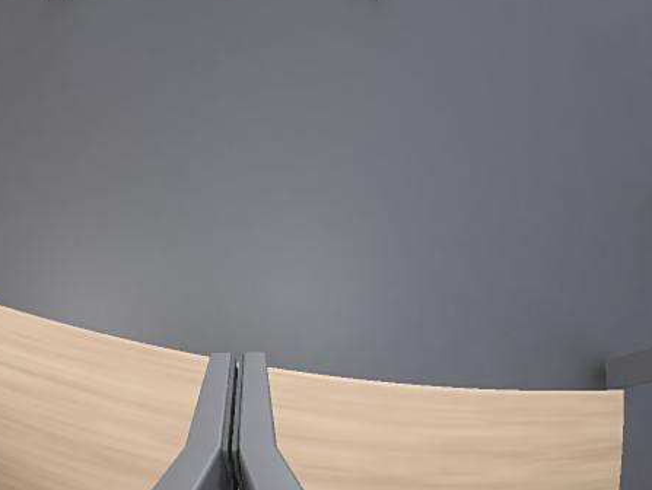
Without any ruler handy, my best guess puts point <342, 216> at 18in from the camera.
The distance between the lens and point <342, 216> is 49.3in.
